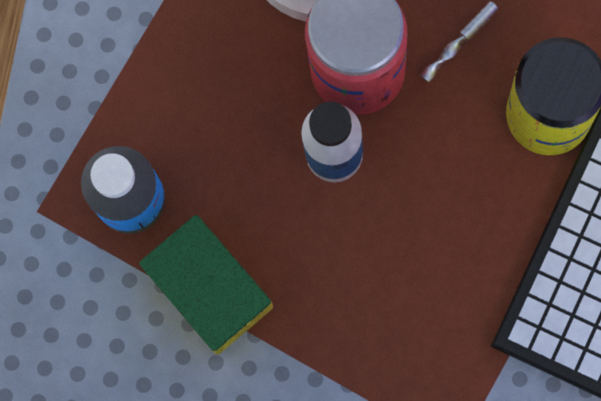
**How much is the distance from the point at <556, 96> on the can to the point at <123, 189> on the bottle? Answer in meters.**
0.31 meters.

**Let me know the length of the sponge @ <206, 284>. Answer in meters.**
0.09 meters.

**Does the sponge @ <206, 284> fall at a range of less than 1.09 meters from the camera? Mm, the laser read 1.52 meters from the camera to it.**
No.

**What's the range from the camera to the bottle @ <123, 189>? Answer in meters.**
1.46 meters.

